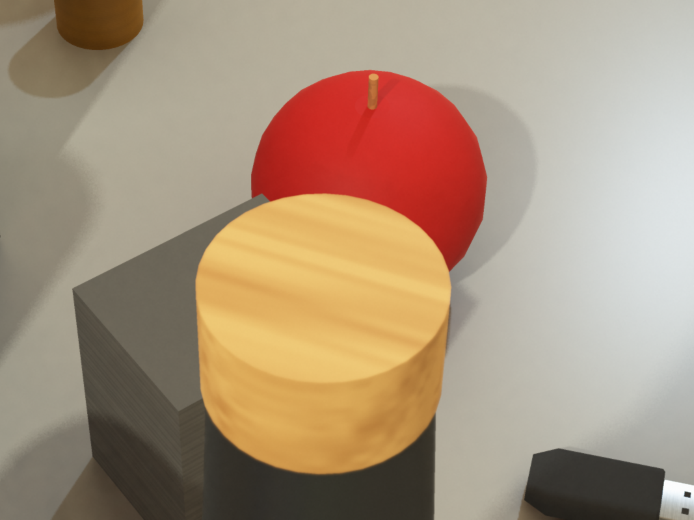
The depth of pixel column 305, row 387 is 21.7 cm.
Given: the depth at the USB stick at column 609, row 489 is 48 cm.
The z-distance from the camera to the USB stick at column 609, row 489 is 48 cm.
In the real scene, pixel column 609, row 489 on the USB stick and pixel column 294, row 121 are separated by 12.4 cm, point to point.
